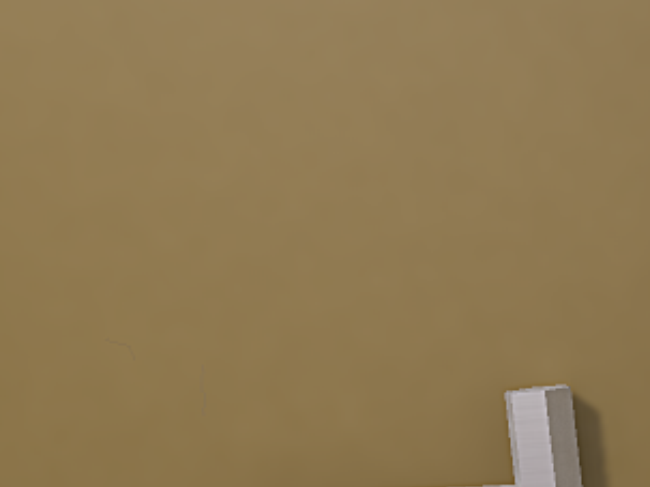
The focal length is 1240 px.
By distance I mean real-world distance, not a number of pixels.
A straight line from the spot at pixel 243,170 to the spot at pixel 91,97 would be 27mm long.
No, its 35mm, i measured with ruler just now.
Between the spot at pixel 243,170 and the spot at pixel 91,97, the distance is 35mm.
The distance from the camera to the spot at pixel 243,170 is 218mm.
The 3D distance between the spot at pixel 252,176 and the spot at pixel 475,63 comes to 45mm.
